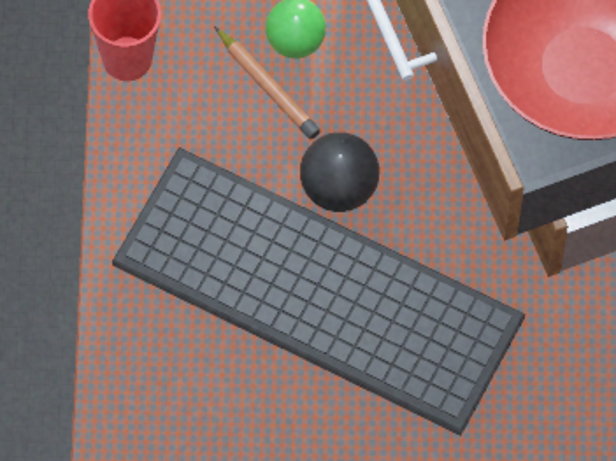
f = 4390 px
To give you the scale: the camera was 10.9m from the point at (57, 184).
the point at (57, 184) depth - 10.9m
